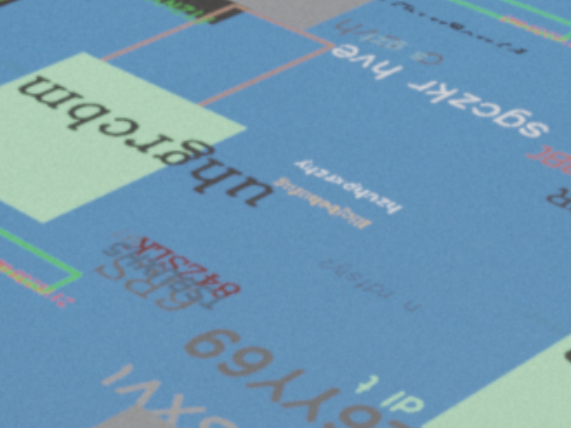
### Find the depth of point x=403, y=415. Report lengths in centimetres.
33.5

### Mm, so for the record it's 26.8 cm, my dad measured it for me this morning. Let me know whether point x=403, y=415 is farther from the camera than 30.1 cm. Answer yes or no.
no

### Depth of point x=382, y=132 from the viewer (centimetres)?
33.2

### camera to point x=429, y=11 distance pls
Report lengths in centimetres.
36.9

